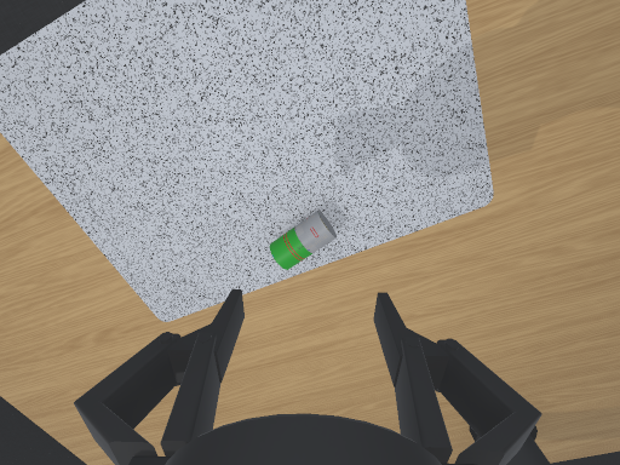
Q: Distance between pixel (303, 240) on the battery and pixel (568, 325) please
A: 36.4 centimetres
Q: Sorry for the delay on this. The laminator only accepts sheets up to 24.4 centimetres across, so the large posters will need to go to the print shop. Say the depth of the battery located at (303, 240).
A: 24.4 centimetres
